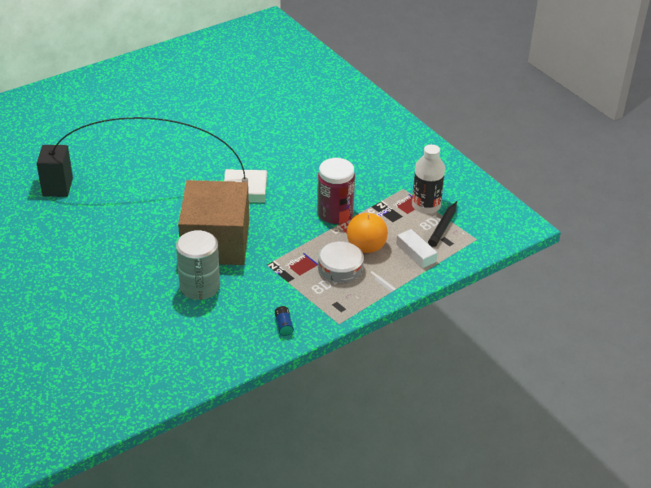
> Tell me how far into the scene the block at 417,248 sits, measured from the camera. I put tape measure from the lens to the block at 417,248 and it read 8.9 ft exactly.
8.9 ft
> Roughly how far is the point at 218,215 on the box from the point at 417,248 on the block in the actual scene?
approximately 1.6 ft
